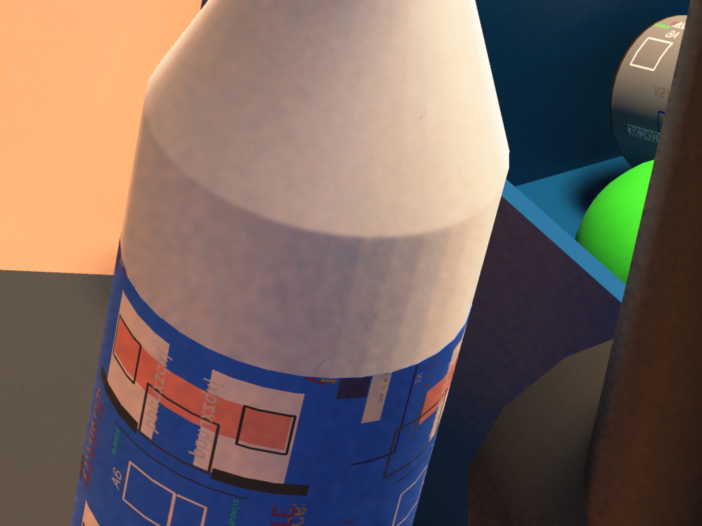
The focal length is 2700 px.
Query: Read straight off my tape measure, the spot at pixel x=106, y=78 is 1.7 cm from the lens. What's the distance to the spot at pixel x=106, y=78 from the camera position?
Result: That 1.7 cm doesn't fit this picture. I'd estimate 89.6 cm.
